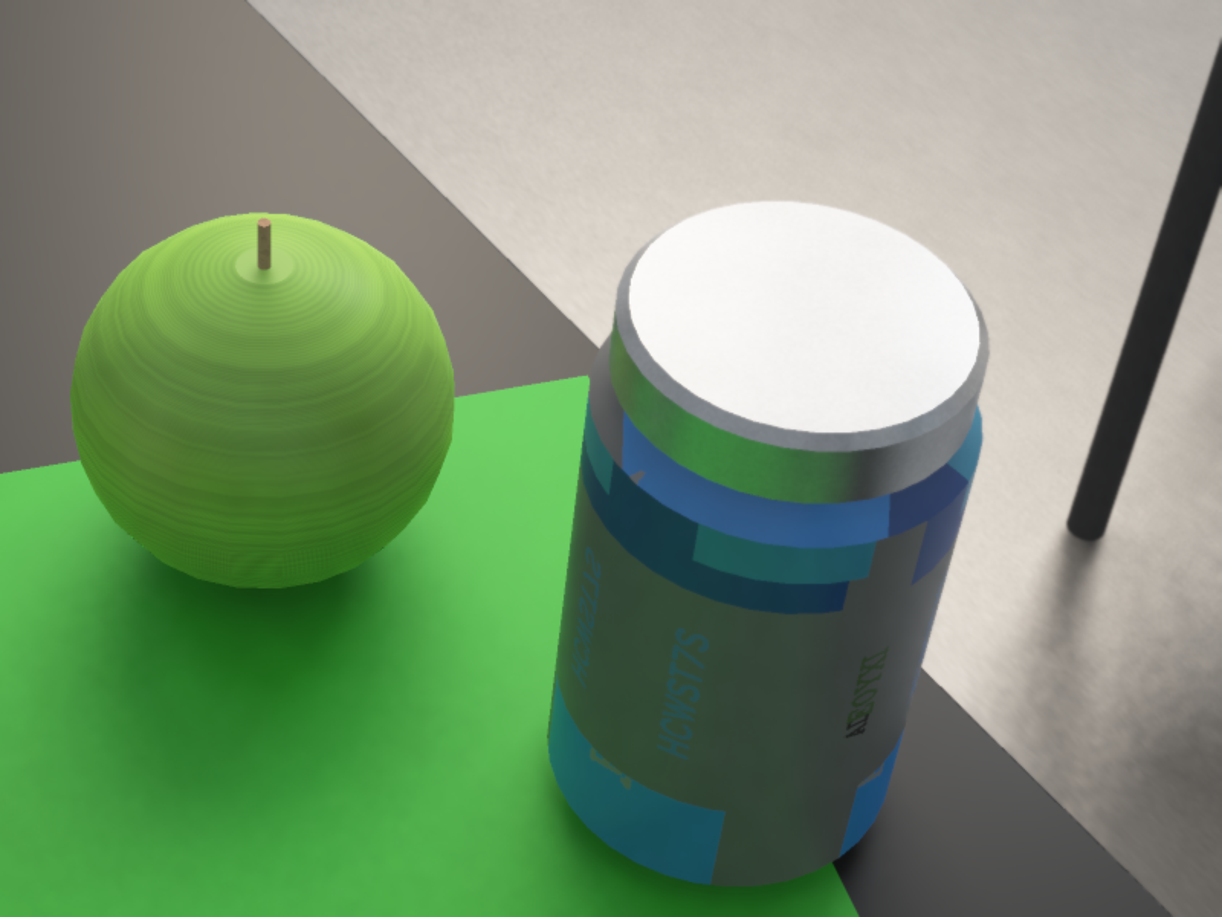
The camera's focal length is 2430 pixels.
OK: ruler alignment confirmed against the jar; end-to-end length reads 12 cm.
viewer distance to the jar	37 cm
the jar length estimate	12 cm
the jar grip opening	6 cm
